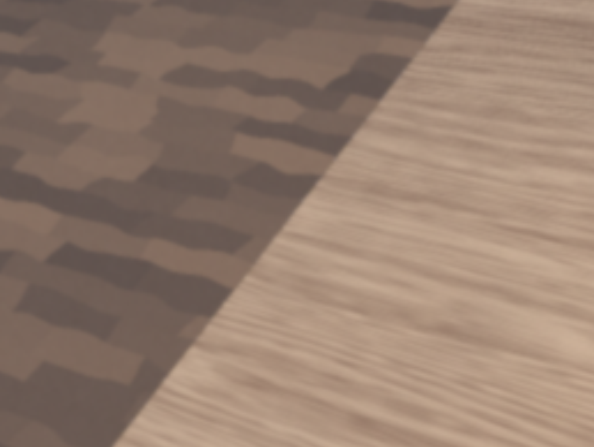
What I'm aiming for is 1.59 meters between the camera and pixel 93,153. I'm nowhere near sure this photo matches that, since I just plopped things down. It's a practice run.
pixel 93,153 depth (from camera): 1.61 meters
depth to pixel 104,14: 1.9 meters
